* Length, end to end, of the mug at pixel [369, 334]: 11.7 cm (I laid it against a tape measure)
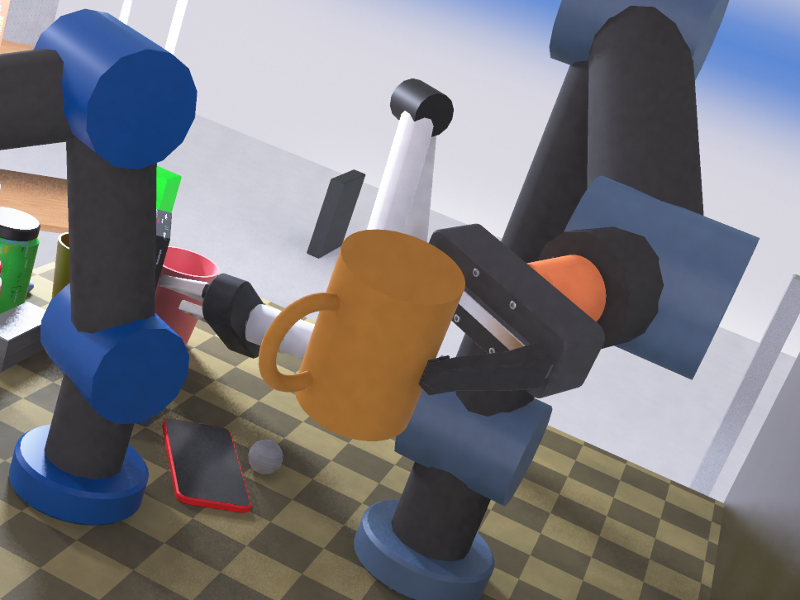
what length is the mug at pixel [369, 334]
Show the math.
True size = 11.7 cm (as stated)
There's nothing to calculate: the length is 11.7 cm.
